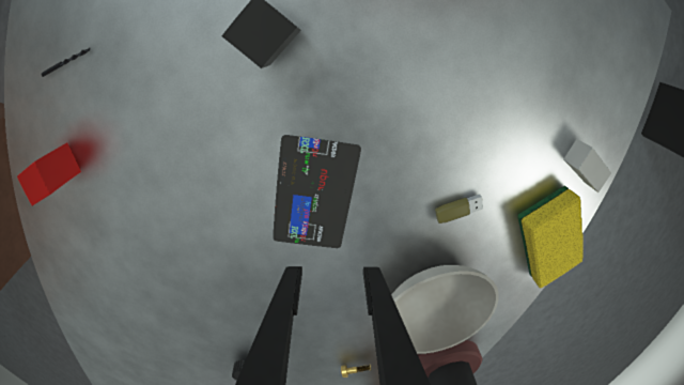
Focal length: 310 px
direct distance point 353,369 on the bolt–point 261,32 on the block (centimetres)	34
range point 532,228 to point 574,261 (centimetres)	9
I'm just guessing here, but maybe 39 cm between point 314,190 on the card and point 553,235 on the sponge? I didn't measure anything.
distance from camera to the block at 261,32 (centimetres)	14
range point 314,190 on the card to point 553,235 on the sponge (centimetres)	21
